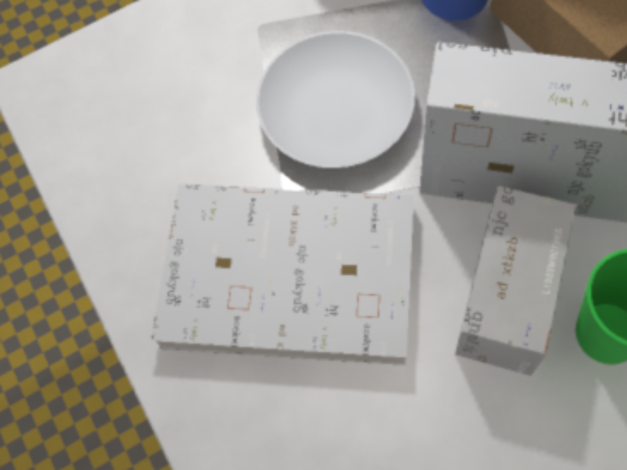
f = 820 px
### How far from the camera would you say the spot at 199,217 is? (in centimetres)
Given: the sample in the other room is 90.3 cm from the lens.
78.8 centimetres

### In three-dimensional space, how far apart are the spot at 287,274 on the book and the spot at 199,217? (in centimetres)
10.5 centimetres

